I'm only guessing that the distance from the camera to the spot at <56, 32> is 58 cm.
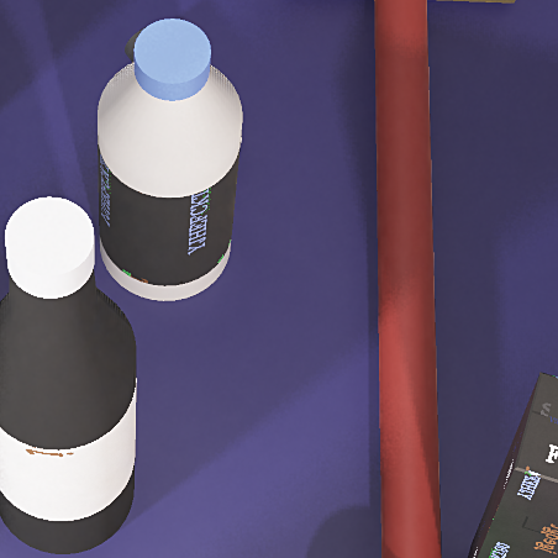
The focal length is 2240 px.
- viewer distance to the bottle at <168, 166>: 89.5 cm
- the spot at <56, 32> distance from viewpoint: 105.9 cm
